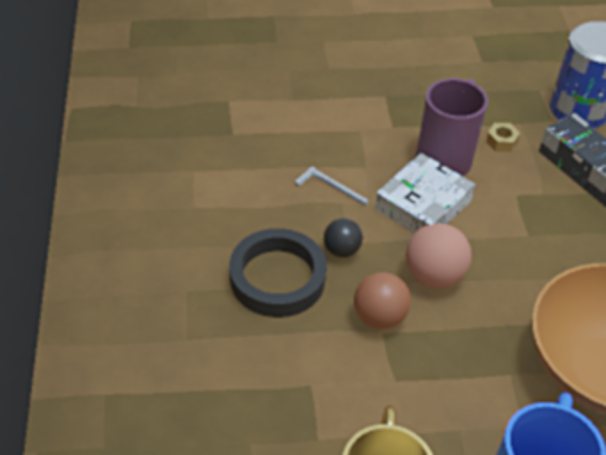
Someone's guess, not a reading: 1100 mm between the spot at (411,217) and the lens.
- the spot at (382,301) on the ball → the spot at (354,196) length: 188 mm
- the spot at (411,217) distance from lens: 1014 mm
